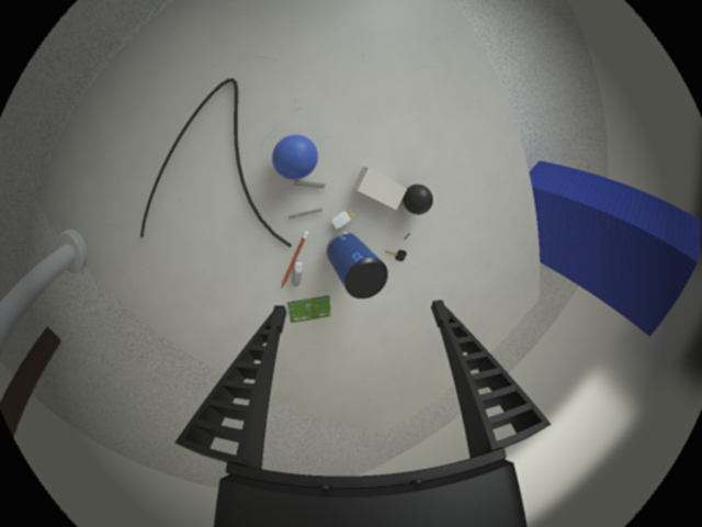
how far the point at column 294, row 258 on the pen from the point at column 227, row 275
12.6 cm.

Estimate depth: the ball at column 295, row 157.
27.7 cm.

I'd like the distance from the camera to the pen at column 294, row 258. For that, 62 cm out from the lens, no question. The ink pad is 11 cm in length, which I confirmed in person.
62 cm.

